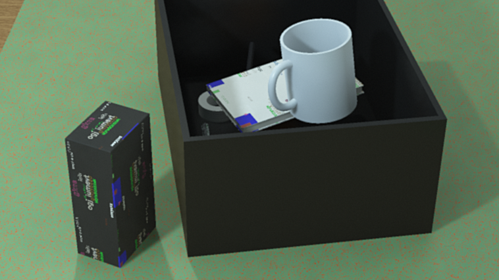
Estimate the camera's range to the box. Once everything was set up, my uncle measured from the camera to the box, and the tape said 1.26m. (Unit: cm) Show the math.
Distance = 126.0 cm, as given
No estimate is needed, so the answer is 126.0 cm.
